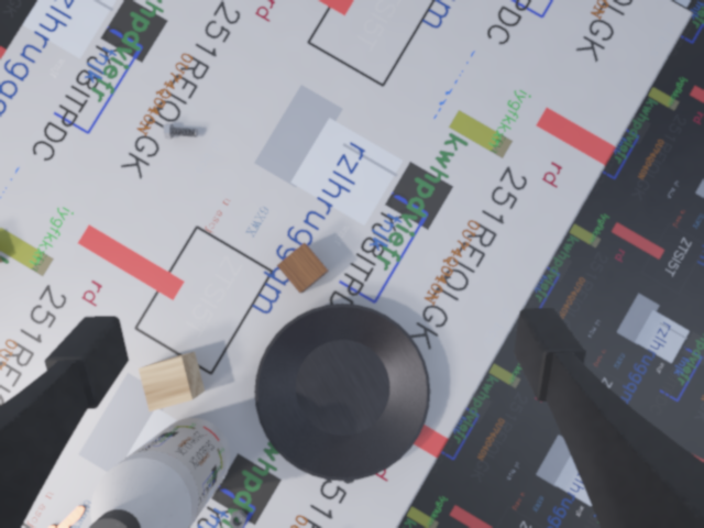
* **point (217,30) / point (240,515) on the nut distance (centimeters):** 43.3
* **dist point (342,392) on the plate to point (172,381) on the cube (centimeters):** 14.4
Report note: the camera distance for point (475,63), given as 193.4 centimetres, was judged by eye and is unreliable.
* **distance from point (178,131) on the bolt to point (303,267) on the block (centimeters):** 16.8
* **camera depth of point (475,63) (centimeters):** 47.9
